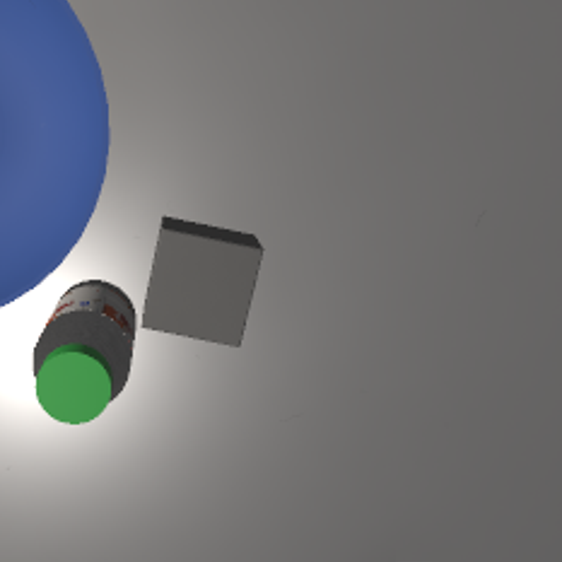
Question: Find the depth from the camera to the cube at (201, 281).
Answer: 42.1cm.

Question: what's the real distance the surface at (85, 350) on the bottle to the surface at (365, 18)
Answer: 21.2cm.

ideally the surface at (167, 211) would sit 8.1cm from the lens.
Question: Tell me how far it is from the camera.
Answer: 46cm.

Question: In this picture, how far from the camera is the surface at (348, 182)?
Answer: 46.9cm.

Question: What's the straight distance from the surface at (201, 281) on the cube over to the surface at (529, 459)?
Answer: 21.3cm.

